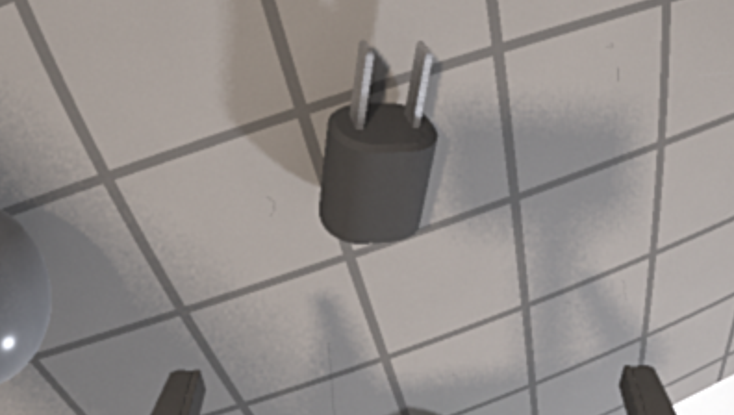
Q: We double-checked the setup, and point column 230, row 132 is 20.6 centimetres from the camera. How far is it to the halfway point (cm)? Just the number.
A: 10.3
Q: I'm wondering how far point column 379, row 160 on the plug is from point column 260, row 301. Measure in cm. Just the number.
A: 8.4
